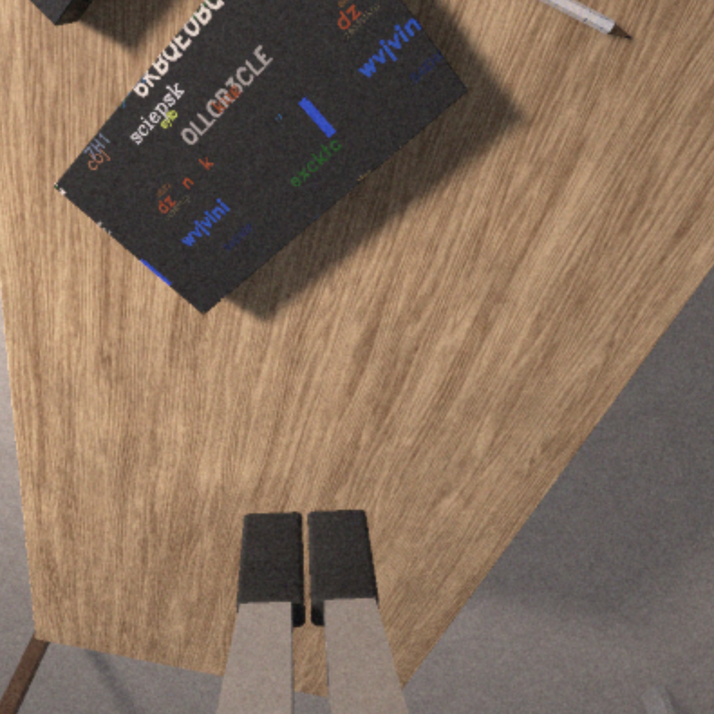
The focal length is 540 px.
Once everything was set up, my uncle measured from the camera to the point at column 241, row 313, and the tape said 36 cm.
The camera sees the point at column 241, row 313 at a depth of 36 cm.
